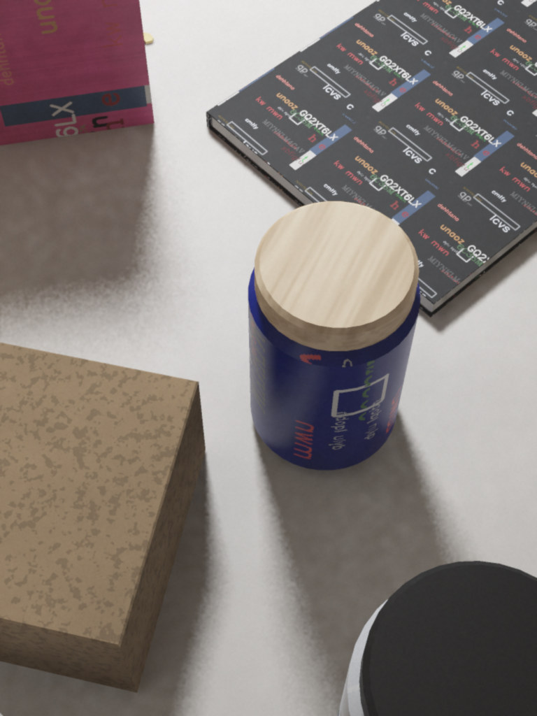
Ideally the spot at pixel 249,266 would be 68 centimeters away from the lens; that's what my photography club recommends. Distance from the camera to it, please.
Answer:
55.4 centimeters
